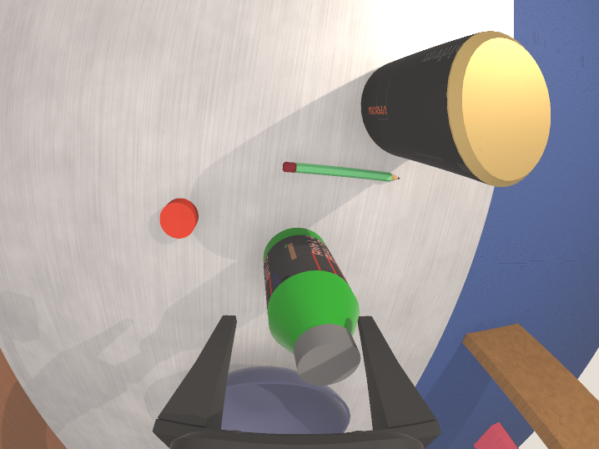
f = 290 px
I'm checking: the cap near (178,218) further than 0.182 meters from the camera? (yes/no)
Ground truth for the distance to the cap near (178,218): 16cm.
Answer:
no
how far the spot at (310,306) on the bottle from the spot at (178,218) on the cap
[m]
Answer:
0.096 meters
